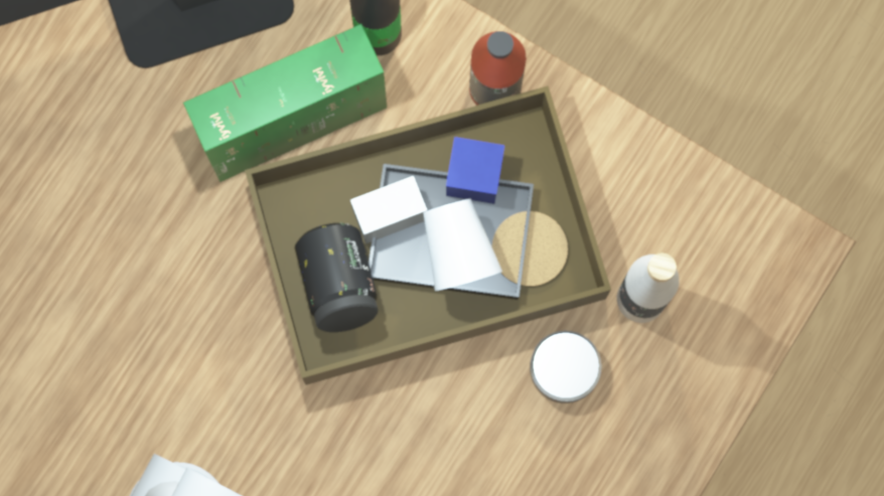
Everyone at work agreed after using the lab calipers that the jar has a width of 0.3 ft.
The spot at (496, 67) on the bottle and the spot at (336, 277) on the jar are 1.2 ft apart.
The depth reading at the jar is 8.8 ft.
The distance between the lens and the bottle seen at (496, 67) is 8.8 ft.
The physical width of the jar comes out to 0.3 ft.
